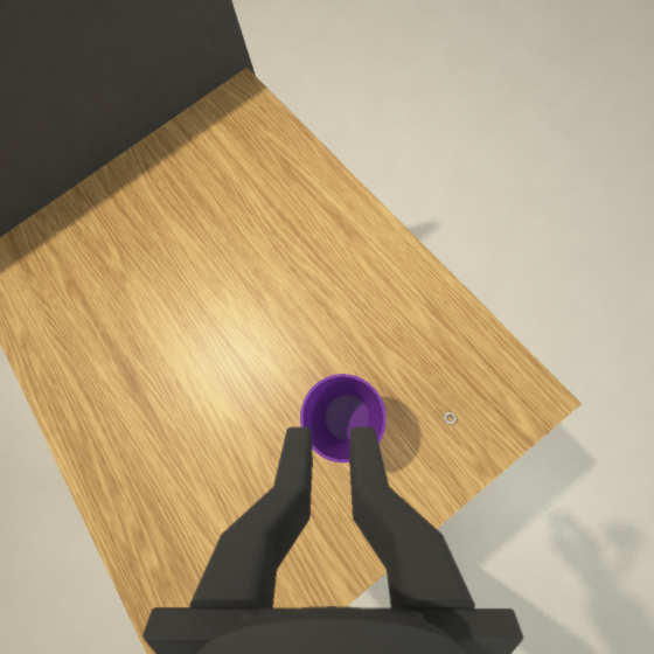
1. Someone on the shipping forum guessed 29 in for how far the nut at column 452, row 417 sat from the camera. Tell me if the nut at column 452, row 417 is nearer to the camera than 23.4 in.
yes
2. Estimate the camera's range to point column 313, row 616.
about 2.6 in
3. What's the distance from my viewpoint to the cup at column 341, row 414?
about 17 in
